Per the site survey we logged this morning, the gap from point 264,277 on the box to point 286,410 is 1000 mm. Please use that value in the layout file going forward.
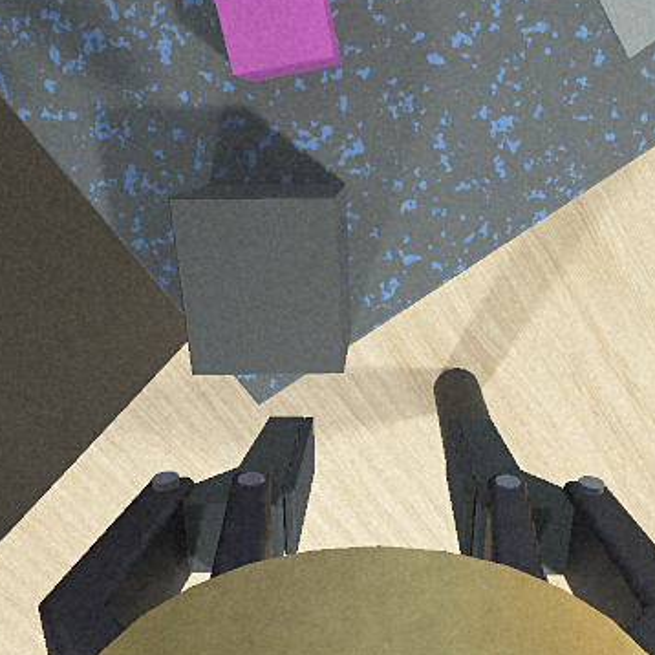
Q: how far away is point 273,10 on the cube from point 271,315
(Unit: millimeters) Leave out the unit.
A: 102
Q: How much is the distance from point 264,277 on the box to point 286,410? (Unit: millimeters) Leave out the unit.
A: 1000
